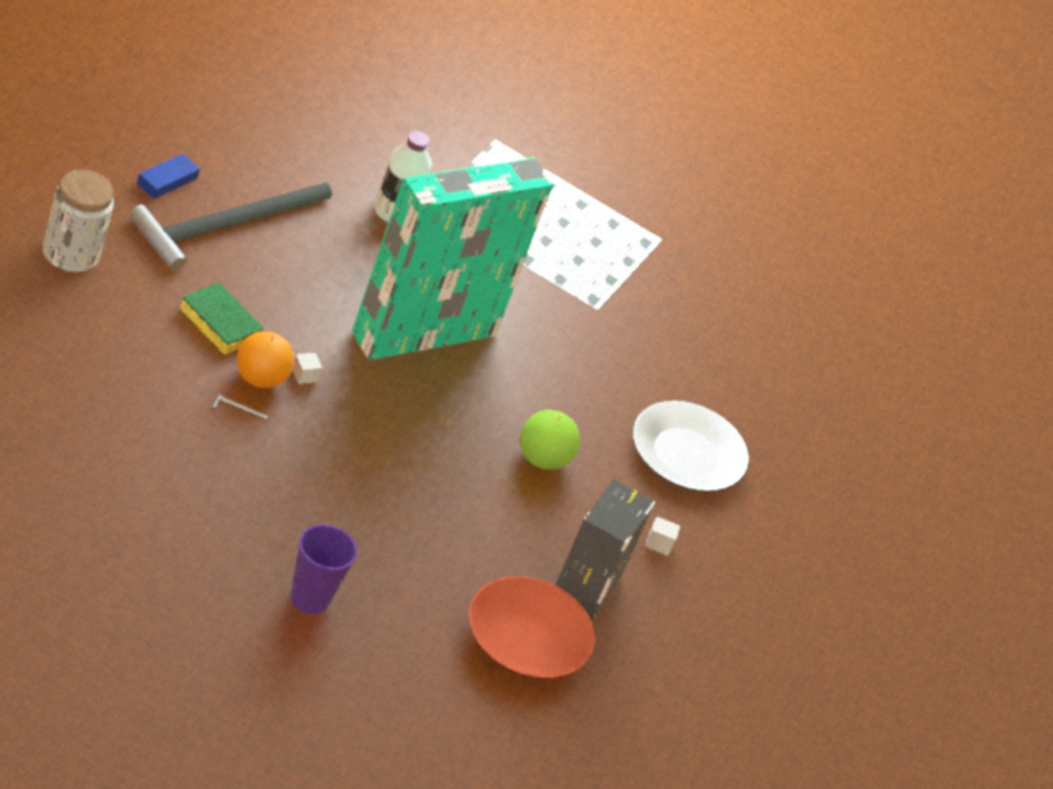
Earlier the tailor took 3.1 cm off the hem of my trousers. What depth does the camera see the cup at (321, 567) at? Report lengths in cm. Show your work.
Physical span ≈ 11.3 cm
Endpoints: (298, 607), (338, 527)
Span in the image = √((338 − 298)² + (607 − 527)²) = 89 px
Focal length ≈ 3220 px
Depth = focal length × physical span ÷ span in the image = 3220 × 11.3 ÷ 89 = 408.8 cm
